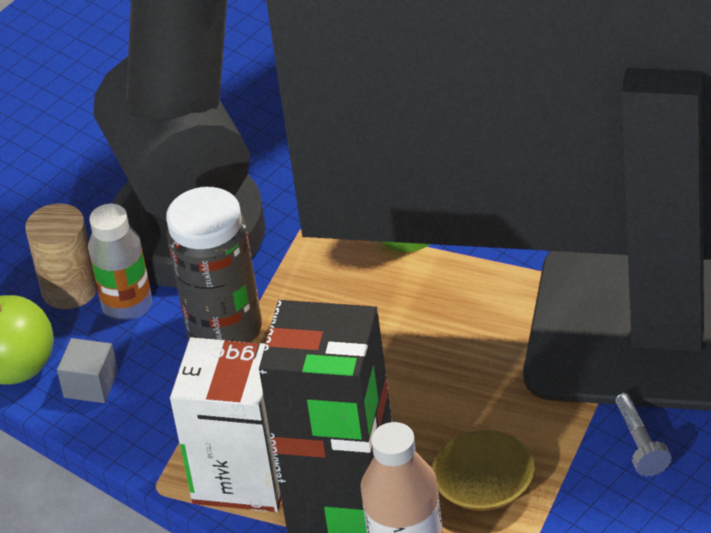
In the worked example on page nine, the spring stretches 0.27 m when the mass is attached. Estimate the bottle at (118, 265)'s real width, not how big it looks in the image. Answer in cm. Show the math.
Distance from the camera ≈ 239.9 cm
Edges: (92, 268), (143, 256)
Apparent size = √((143 − 92)² + (268 − 256)²) = 52 px
Focal length ≈ 2960 px
Real size = distance from the camera × apparent size / focal length = 239.9 × 52 / 2960 = 4.2 cm
